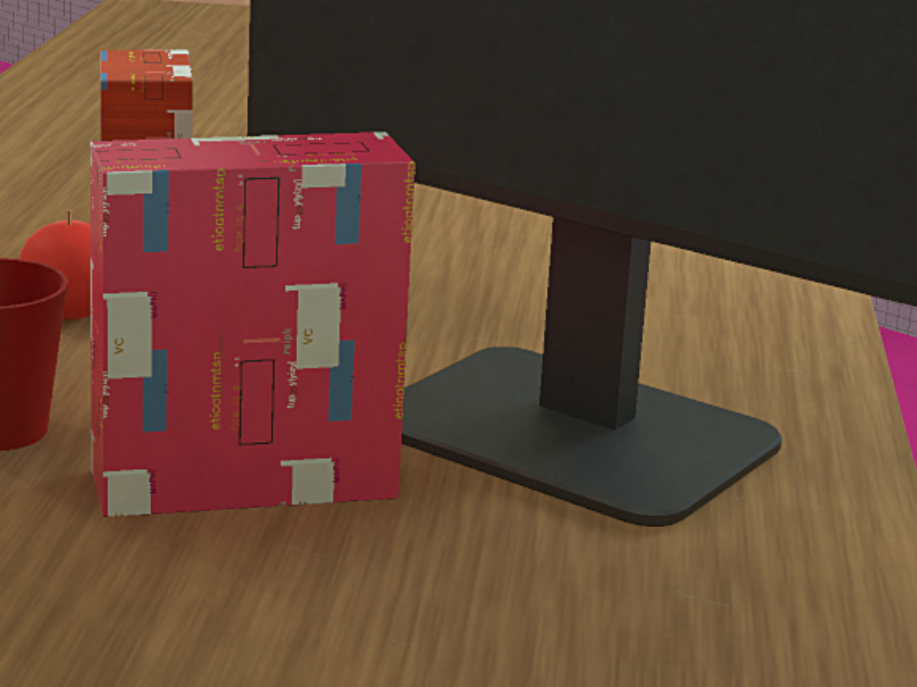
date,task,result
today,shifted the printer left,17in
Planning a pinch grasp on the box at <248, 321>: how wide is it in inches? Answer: 7
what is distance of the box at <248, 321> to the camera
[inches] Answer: 42.5
